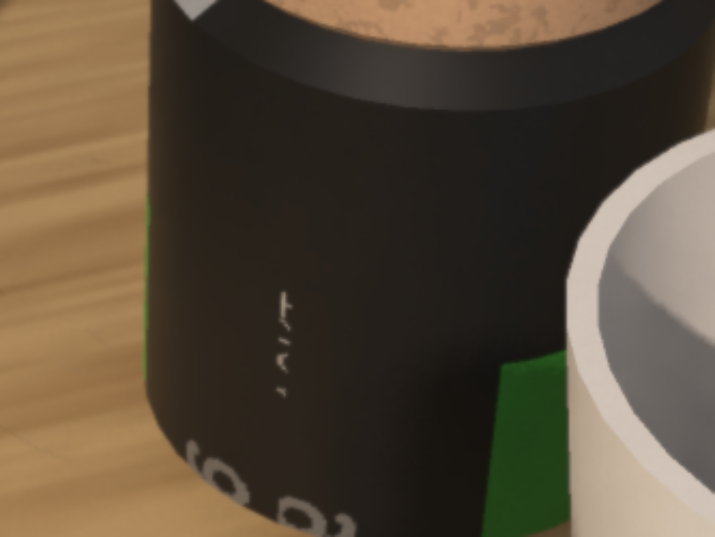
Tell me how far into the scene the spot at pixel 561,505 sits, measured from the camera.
About 395 mm.
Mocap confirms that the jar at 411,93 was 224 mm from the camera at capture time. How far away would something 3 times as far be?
672 mm.
